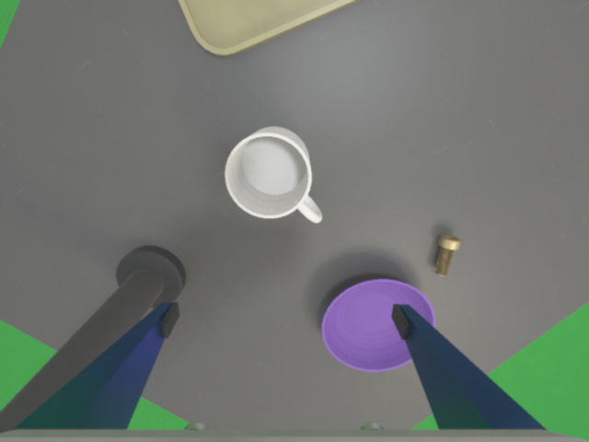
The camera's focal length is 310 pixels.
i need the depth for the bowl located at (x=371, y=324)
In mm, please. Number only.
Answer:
460
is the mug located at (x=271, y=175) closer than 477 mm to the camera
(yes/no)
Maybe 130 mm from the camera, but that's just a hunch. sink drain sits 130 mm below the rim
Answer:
yes
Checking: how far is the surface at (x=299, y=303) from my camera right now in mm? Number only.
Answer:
454
